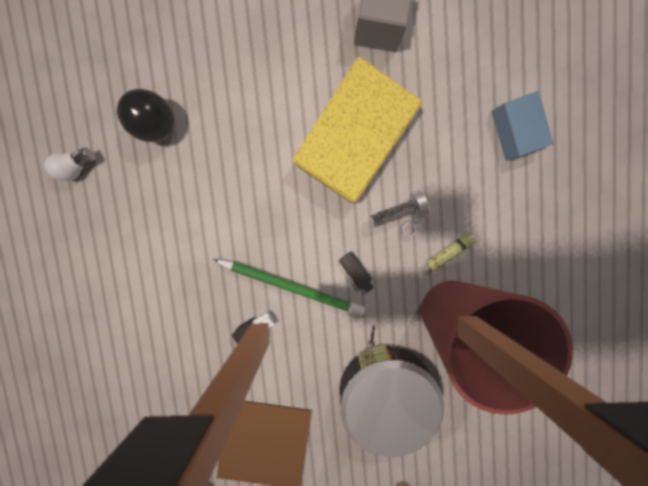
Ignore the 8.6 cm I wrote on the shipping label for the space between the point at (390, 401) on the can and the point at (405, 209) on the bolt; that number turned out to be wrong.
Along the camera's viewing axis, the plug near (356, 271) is 25.2 cm out.
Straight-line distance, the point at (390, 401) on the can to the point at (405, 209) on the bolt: 15.6 cm.
